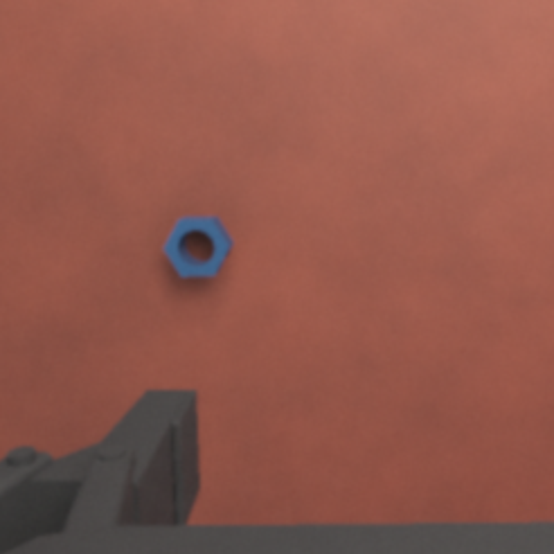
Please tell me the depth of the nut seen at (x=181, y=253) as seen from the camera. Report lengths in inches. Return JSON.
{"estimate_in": 15.8}
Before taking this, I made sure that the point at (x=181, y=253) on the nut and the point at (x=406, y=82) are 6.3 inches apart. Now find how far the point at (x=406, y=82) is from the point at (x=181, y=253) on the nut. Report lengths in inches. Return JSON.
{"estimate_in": 6.3}
